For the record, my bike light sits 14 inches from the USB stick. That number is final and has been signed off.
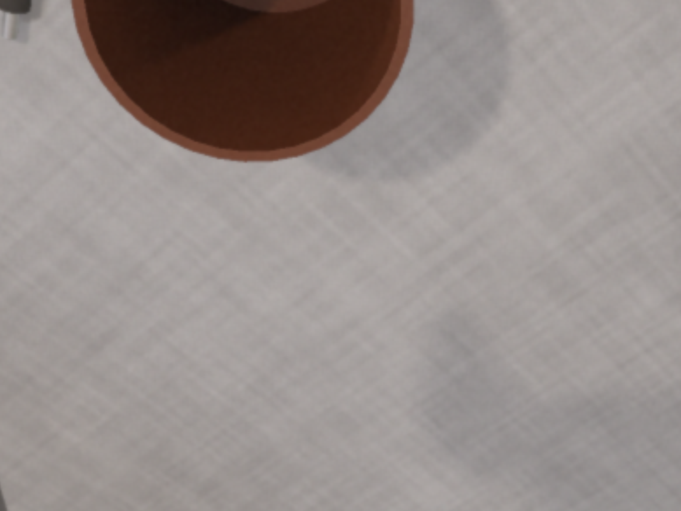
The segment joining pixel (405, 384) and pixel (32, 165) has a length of 6.8 inches.
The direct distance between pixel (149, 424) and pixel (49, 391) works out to 1.7 inches.
